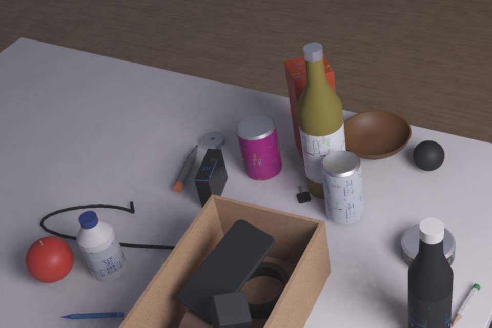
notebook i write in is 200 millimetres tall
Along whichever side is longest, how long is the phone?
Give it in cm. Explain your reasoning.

Depth ≈ 103.5 cm
Endpoints: (193, 311), (259, 229)
Apparent span = √((259 − 193)² + (311 − 229)²) = 105 px
Focal length ≈ 690 px
Physical span = depth × apparent span / focal length = 103.5 × 105 / 690 = 15.8 cm
